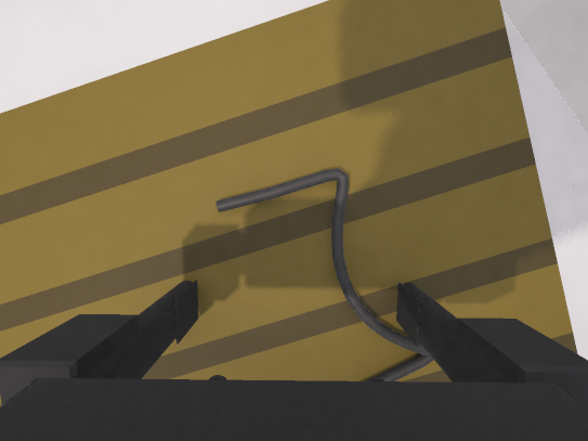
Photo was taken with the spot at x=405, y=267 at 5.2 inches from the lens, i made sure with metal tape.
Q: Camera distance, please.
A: 5.2 inches
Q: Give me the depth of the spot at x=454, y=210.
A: Roughly 5.1 inches
